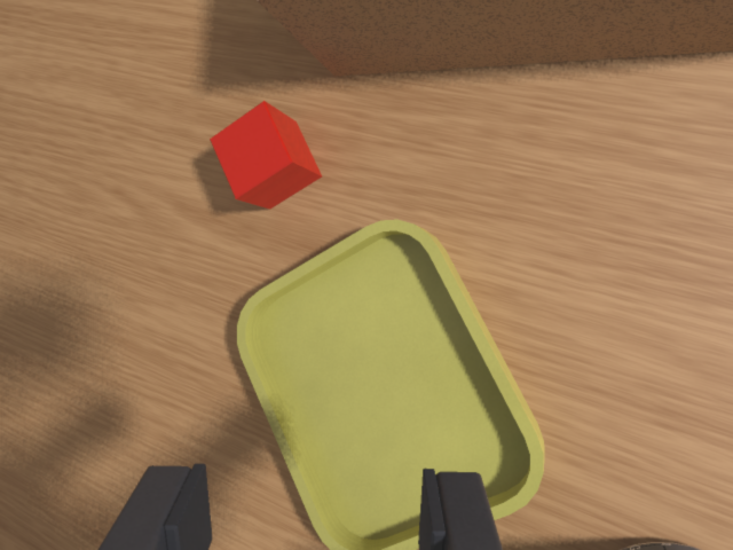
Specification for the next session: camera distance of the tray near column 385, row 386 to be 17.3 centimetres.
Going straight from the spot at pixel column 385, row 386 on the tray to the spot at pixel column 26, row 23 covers 28.3 centimetres.
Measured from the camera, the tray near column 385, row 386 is 21.4 centimetres away.
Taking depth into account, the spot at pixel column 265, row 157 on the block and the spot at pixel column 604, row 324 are 14.2 centimetres apart.
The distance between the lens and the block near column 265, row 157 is 20.7 centimetres.
